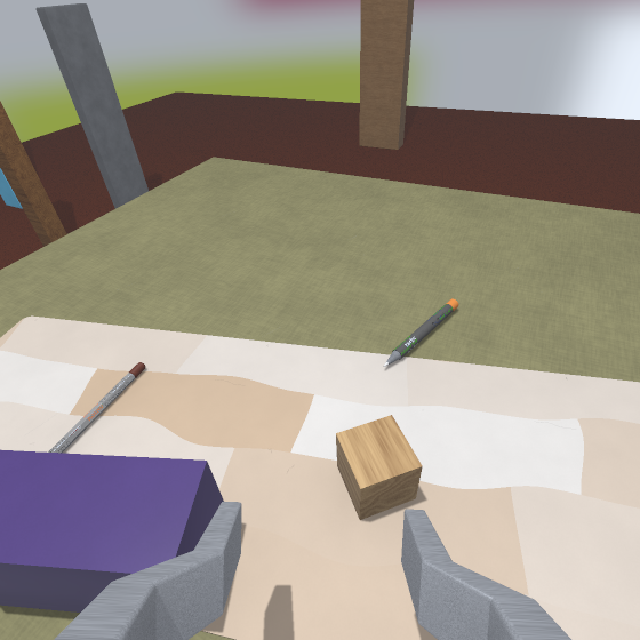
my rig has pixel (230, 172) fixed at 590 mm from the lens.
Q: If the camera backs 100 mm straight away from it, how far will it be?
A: 690 mm
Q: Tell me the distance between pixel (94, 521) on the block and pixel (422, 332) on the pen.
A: 224 mm
